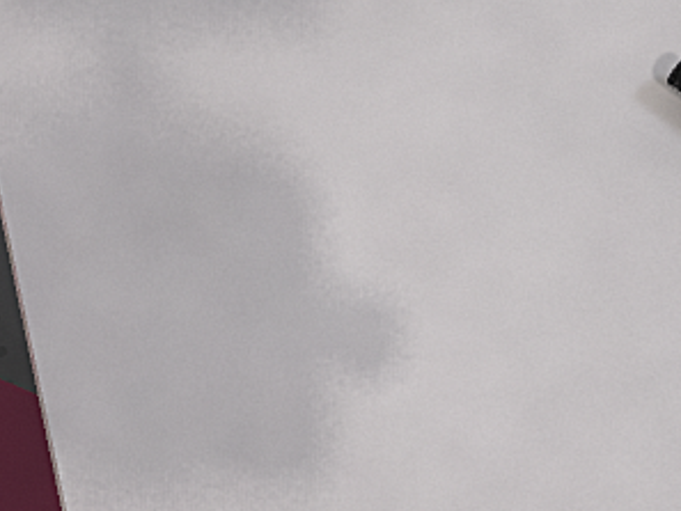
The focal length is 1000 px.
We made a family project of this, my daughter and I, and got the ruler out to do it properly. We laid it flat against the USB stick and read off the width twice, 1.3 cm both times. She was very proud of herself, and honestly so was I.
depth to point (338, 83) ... 25.8 cm
